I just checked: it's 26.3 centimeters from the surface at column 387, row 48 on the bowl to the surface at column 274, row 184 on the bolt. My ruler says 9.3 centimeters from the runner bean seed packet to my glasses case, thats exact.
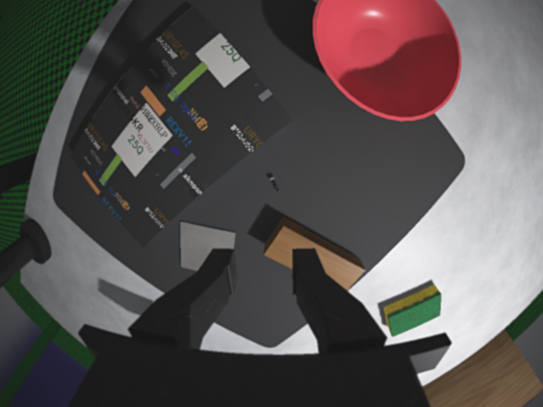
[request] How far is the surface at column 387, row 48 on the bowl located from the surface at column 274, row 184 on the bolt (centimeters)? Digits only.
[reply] 26.3
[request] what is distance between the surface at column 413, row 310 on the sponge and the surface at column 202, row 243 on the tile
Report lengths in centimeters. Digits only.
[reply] 43.3
